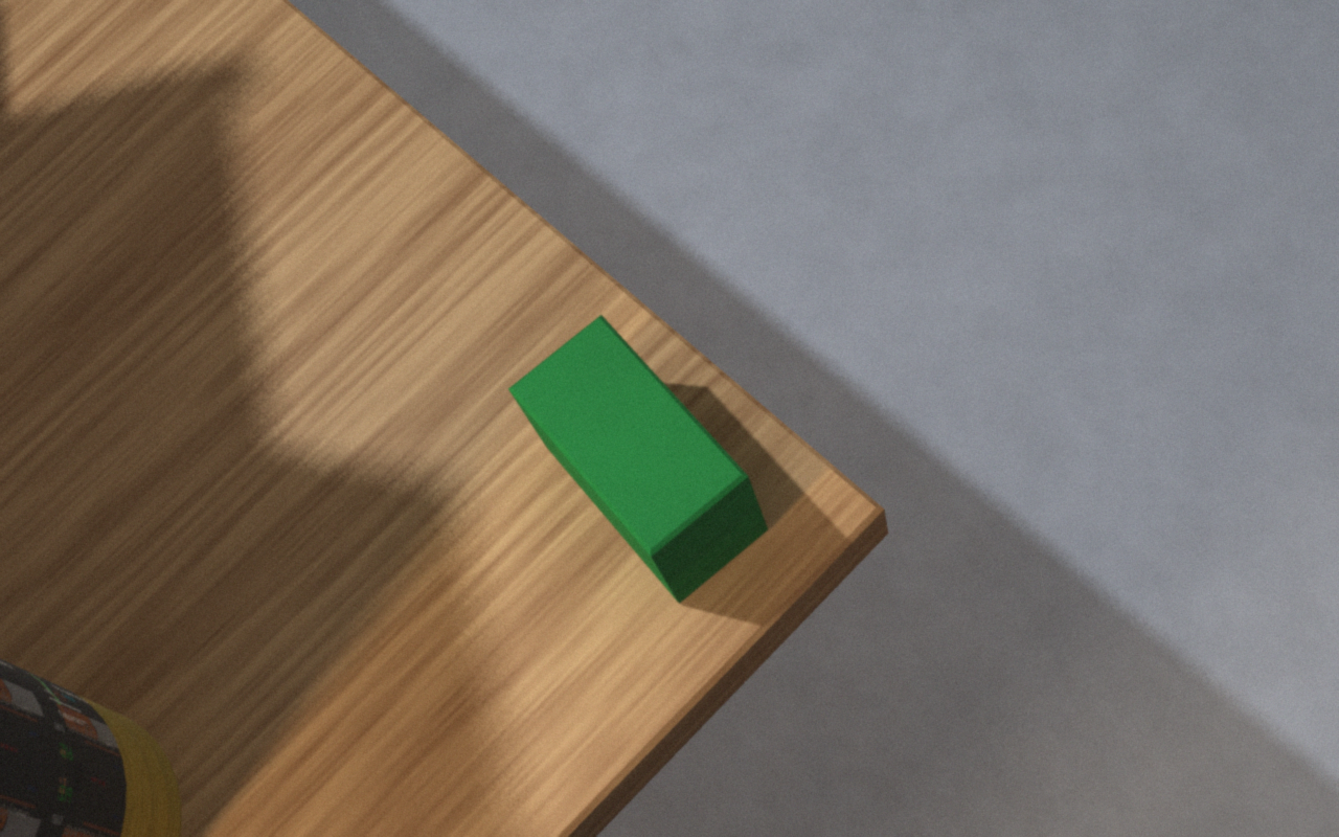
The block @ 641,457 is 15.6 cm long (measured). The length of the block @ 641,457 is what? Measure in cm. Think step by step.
True size = 15.6 cm, as given
There's nothing to calculate: the length is 15.6 cm.
